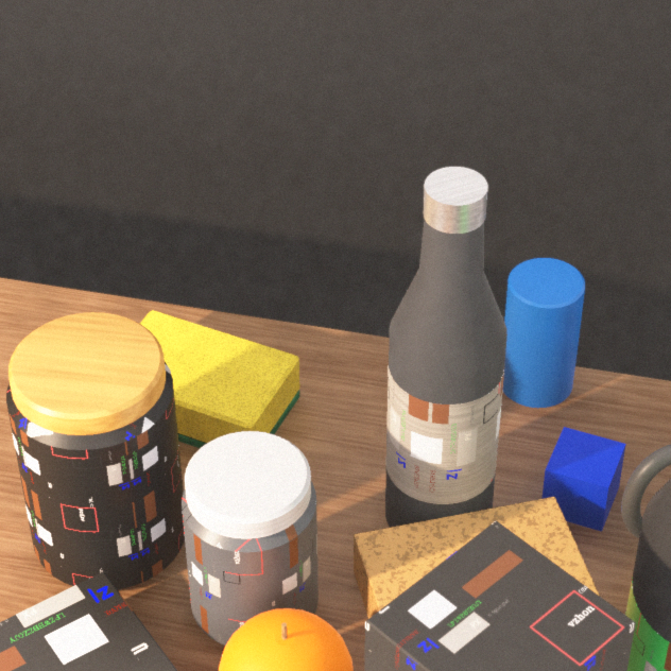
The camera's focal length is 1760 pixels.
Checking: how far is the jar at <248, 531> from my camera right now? approximately 852 mm
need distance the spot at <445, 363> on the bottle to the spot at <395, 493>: approximately 111 mm
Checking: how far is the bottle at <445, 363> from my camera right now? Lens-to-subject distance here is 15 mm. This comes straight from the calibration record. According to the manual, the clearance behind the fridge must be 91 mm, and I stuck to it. 15 mm can't be right. It looks like about 872 mm.
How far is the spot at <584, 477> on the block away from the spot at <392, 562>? approximately 121 mm
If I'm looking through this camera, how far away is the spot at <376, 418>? approximately 1044 mm
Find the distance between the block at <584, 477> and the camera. approximately 960 mm
